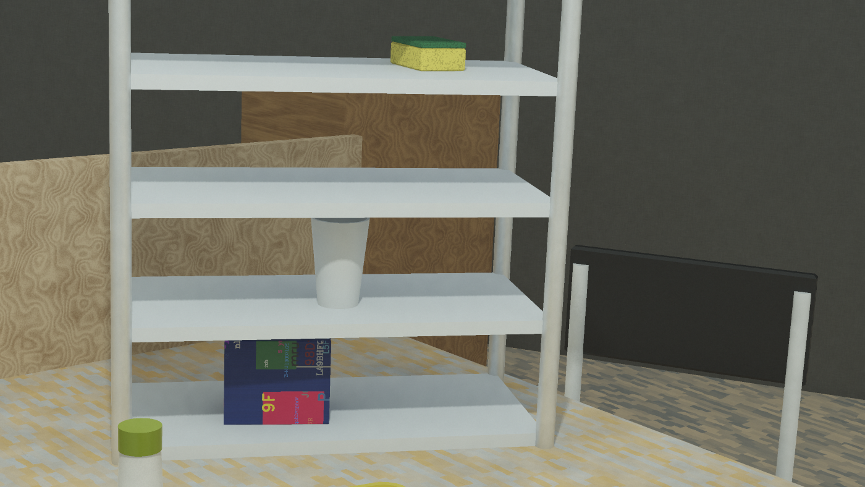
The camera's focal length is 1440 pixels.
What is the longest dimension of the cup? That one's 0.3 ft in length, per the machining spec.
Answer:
0.3 ft, as you mentioned.
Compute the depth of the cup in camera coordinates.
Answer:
That's 4.5 ft.
